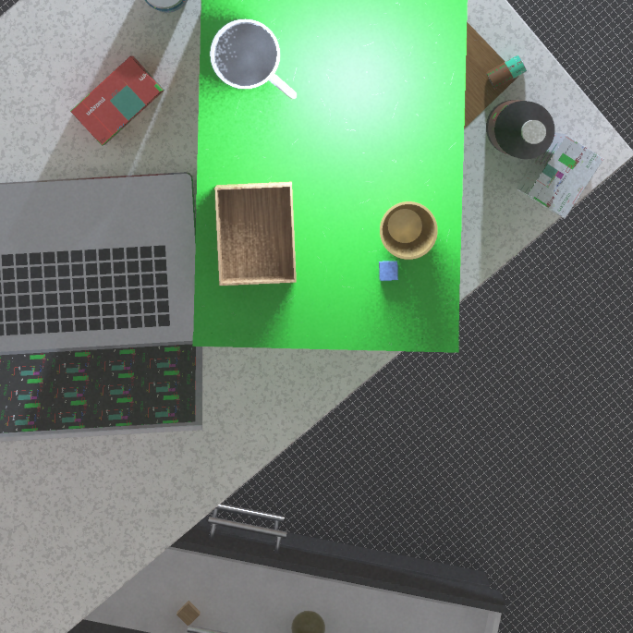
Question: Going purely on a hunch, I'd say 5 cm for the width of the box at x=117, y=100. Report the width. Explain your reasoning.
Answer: Distance from the camera ≈ 359.6 cm
Opposite edges: (100, 82), (133, 118)
Apparent size = sqrt((133 - 100)^2 + (118 - 82)^2) = 49 px
Focal length ≈ 2670 px
Actual size = distance from the camera * apparent size / focal length = 359.6 * 49 / 2670 = 6.6 cm
